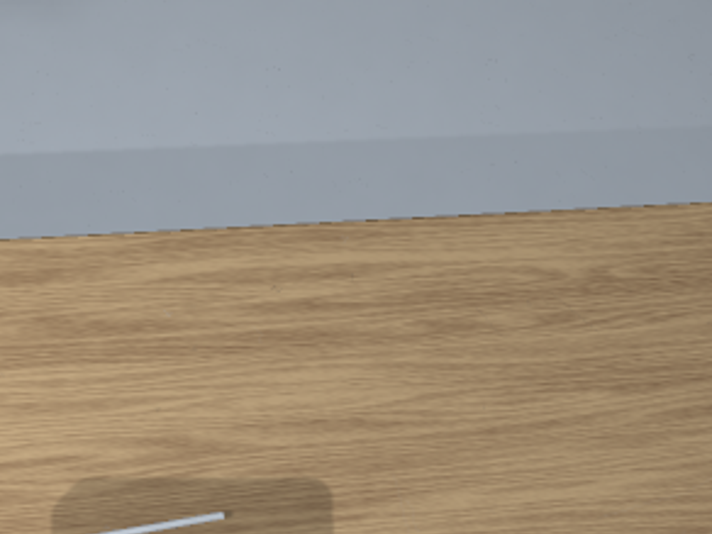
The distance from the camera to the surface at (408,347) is 0.469 m.
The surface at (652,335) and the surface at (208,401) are 0.224 m apart.
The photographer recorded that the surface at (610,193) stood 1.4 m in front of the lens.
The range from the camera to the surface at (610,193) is 1.4 m.
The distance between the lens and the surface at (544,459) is 0.458 m.
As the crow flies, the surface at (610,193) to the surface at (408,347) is 0.999 m.
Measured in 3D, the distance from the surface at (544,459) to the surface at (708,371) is 0.1 m.
